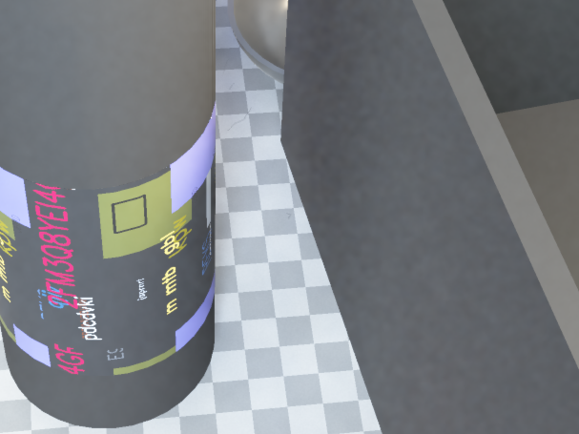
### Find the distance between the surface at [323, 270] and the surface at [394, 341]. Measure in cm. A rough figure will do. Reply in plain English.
It comes to 11 centimetres.

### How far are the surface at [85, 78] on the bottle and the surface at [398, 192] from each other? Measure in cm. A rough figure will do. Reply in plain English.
13 centimetres

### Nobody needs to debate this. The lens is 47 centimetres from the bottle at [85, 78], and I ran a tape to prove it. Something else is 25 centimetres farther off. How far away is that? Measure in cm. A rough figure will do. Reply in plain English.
That comes to 72 centimetres.

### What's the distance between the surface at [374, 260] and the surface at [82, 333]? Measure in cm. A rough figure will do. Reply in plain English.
Straight line: 11 centimetres.

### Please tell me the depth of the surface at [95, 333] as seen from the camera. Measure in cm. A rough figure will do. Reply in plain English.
58 centimetres.

